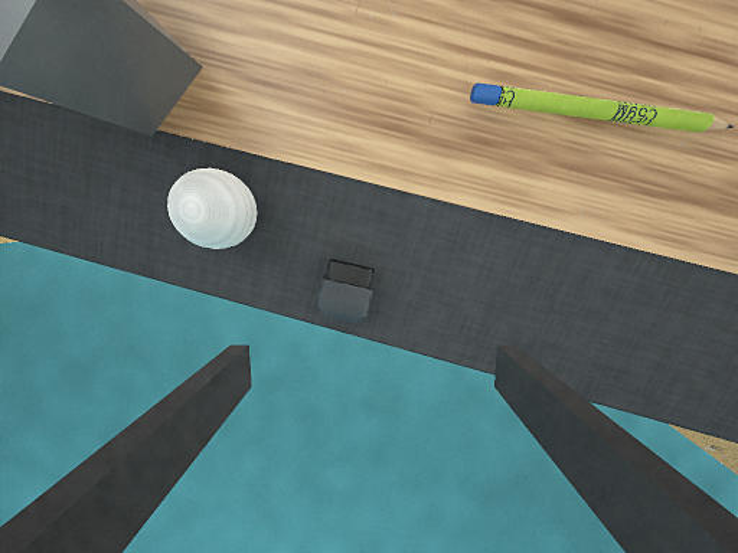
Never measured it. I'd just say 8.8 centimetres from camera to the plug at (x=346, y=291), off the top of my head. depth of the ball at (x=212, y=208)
I'd say 12.9 centimetres.
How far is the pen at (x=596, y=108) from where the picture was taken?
The pen at (x=596, y=108) sits about 14.2 centimetres away.
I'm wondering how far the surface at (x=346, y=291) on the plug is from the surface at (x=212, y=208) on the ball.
7.7 centimetres
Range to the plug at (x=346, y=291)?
Maybe 16.1 centimetres.
